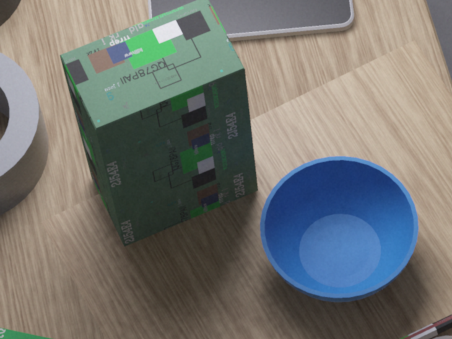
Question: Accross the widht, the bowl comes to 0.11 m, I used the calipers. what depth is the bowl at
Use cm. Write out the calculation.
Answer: Physical size ≈ 11.0 cm (given)
Endpoints: (285, 281), (392, 174)
Size in the image = √((392 − 285)² + (281 − 174)²) = 151 px
Focal length ≈ 2100 px
Distance from the camera = focal length × physical size / size in the image = 2100 × 11.0 / 151 = 153.0 cm
